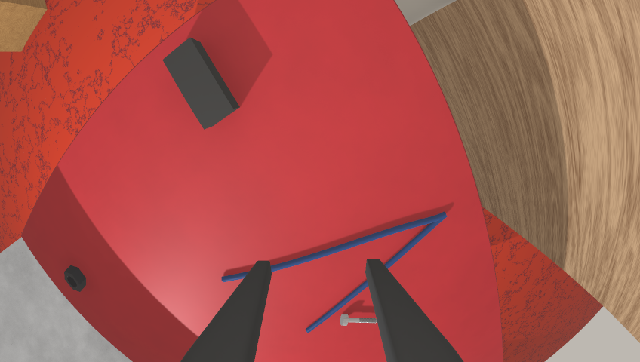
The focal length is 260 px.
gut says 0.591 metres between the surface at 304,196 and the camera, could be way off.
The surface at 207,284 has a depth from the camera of 0.252 metres.
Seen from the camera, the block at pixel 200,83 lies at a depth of 0.169 metres.
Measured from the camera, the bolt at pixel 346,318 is 0.265 metres away.
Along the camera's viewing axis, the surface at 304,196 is 0.226 metres out.
